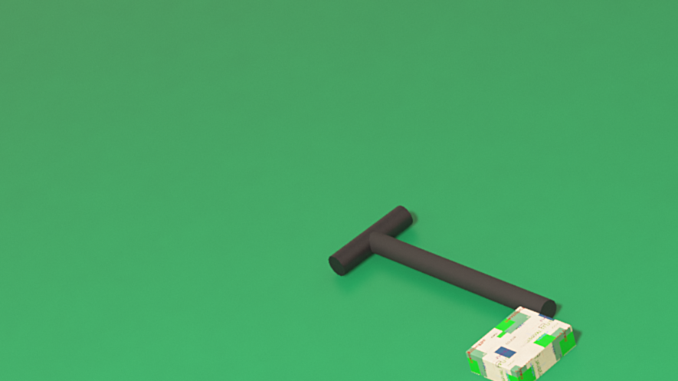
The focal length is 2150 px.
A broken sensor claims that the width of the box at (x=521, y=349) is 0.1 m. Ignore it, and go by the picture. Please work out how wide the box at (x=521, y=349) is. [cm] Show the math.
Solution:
Distance from the camera: about 221.3 cm
Endpoints: (487, 377), (554, 319)
Apparent span = sqrt((554 - 487)^2 + (377 - 319)^2) = 89 px
True span = distance from the camera * apparent span / focal length = 221.3 * 89 / 2150 = 9.2 cm
